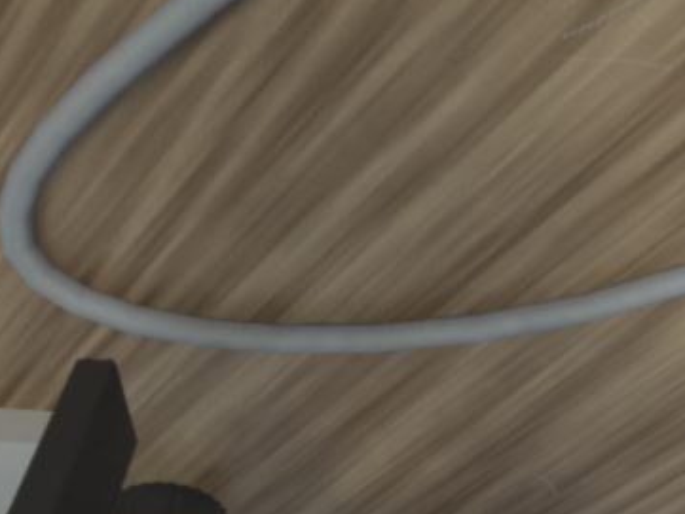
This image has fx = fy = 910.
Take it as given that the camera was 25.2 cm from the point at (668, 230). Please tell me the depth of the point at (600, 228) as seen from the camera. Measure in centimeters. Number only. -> 25.3
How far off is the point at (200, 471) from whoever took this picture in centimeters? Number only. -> 33.6
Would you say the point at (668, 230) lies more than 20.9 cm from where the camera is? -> Yes.
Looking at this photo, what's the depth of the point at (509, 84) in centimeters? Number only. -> 22.4
